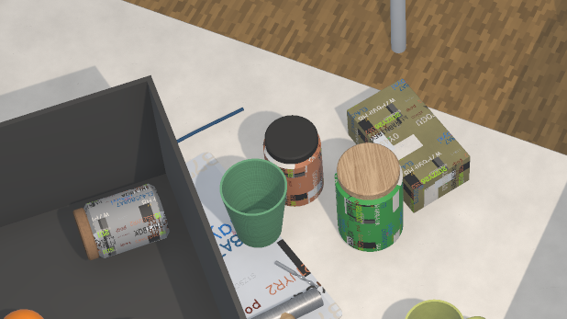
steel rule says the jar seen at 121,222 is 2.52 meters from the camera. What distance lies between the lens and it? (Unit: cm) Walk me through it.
Distance ~ 252.0 cm (from the question)
There's nothing to calculate: the depth is 252.0 cm.
